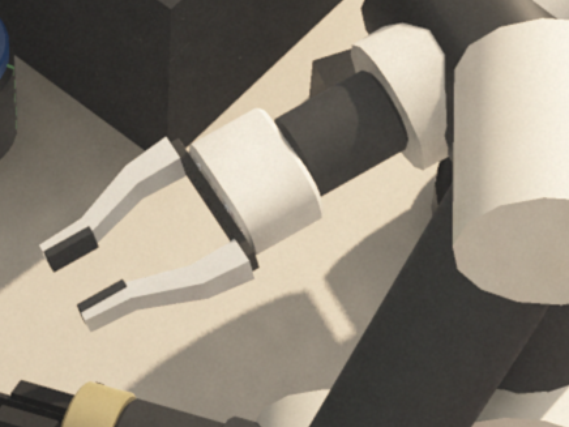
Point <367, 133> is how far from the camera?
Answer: Approximately 1.65m
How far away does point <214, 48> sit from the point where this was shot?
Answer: Approximately 1.83m
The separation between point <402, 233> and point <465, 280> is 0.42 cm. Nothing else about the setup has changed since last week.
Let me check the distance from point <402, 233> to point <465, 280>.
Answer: About 0.42m, going by the photo. Is 0.42 cm a typo?
